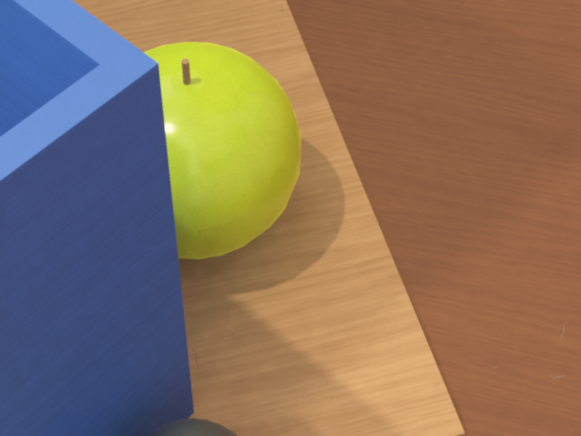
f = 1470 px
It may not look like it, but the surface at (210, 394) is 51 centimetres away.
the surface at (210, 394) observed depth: 51 centimetres
